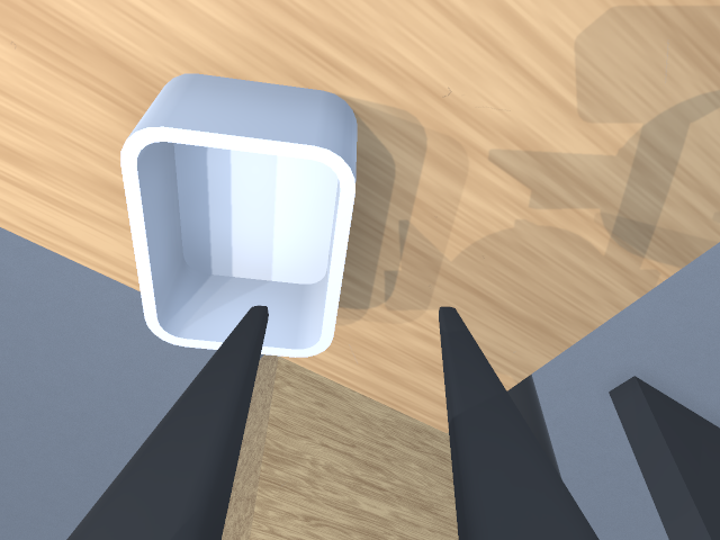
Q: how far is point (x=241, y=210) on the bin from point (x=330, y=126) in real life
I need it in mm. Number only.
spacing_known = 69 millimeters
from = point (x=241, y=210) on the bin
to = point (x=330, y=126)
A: 69
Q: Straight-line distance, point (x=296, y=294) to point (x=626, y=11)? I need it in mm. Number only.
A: 168
